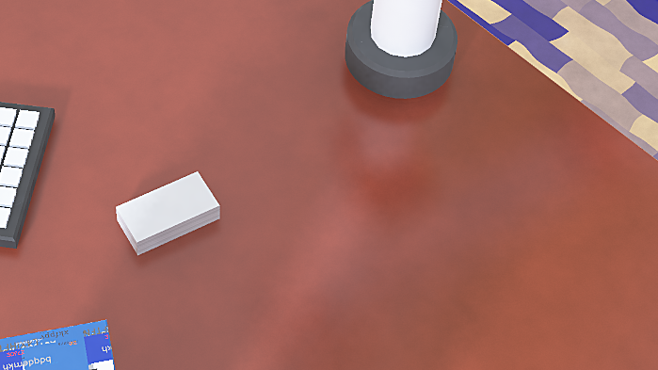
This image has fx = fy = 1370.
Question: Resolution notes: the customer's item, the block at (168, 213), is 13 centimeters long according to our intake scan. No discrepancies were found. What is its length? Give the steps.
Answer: Physical size ≈ 13.0 cm, as given
There's nothing to calculate: the length is 13.0 cm.
